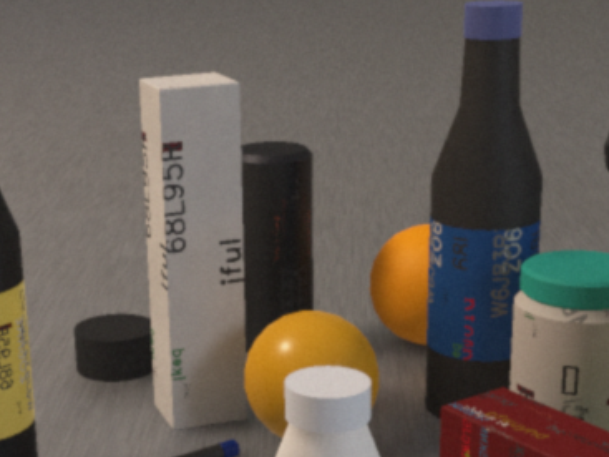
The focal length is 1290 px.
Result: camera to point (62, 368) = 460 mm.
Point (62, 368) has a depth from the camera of 460 mm.
